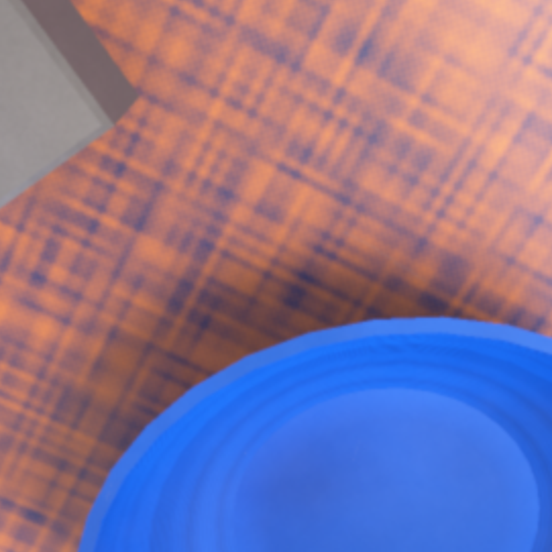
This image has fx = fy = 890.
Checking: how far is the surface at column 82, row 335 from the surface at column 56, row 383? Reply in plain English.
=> The straight-line distance between the surface at column 82, row 335 and the surface at column 56, row 383 is 1.5cm.
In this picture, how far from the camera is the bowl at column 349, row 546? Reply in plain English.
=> The bowl at column 349, row 546 has a depth from the camera of 22cm.
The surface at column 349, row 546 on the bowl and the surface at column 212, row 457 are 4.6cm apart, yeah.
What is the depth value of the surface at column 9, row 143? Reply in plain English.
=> The range from the camera to the surface at column 9, row 143 is 15.6cm.
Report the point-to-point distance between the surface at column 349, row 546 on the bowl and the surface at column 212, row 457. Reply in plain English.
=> Measured in 3D, the distance from the surface at column 349, row 546 on the bowl to the surface at column 212, row 457 is 4.6cm.
